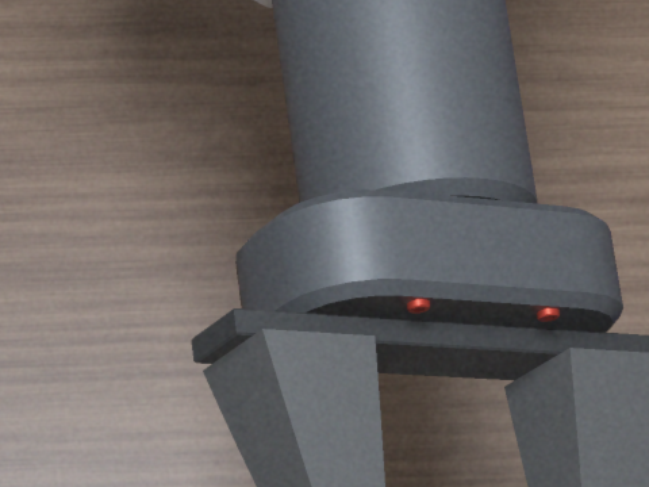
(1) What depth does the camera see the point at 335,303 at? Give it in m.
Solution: 0.664 m
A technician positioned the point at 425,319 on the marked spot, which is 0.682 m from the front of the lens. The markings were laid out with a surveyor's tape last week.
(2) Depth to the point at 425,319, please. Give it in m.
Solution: 0.682 m
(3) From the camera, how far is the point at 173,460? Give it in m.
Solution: 0.948 m
